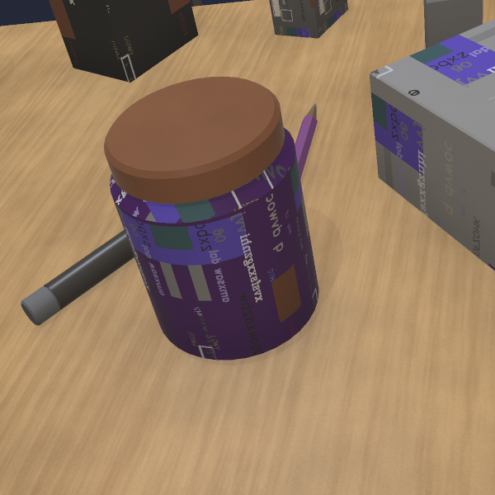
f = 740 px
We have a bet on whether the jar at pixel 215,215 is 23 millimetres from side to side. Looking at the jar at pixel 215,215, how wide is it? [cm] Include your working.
Depth ~ 29.7 cm
Endpoints: (127, 234), (304, 204)
Span in pixels = sqrt((304 - 127)**2 + (234 - 204)**2) = 180 px
True span = depth * span in pixels / focal length = 29.7 * 180 / 740 = 7.2 cm
